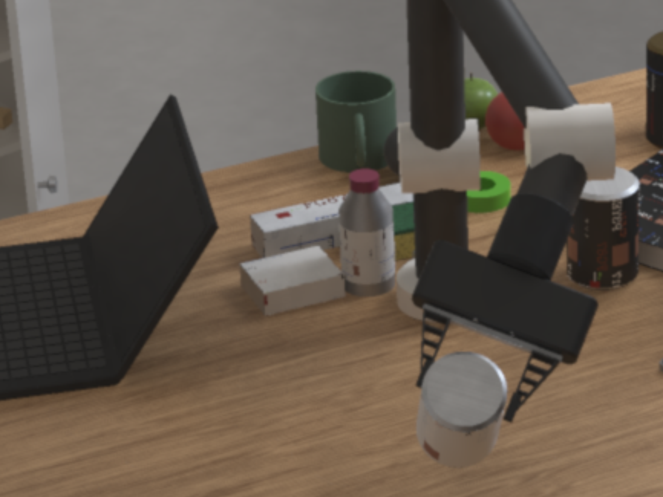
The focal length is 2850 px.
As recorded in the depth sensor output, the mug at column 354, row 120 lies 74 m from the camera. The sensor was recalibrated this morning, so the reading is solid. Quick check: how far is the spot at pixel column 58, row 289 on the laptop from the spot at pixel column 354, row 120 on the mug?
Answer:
0.4 m.
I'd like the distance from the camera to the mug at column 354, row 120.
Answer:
Roughly 3.12 m. The 74 m figure must have the wrong number or unit.
